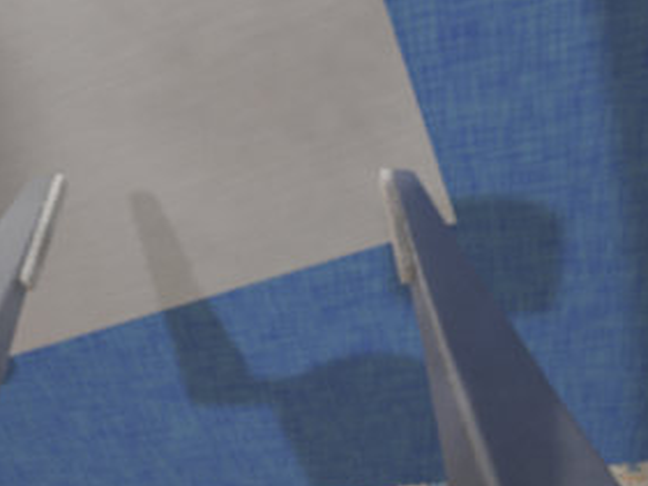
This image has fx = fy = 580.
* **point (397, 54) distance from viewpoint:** 16 cm
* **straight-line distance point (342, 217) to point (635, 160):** 9 cm
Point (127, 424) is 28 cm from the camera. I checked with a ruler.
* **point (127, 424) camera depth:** 28 cm
